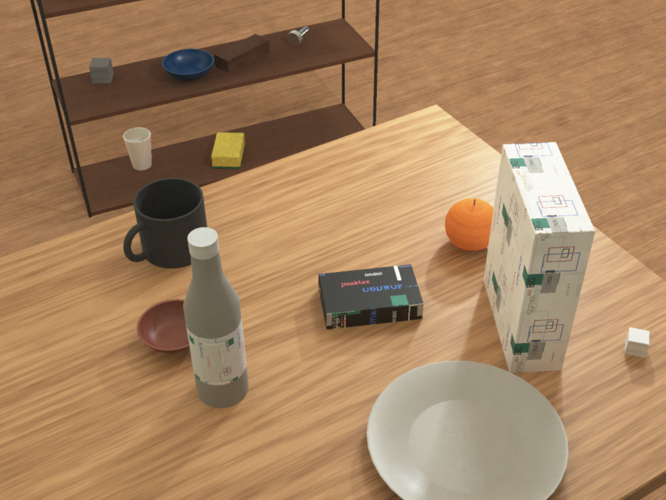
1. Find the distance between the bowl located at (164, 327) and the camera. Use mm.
Maybe 1121 mm.
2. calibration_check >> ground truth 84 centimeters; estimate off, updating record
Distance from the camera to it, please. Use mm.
According to the information above, 840 mm.
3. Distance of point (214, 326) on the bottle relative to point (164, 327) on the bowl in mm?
It comes to 149 mm.
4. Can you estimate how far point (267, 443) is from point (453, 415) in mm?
It comes to 157 mm.
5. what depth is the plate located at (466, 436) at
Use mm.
Depth: 744 mm.
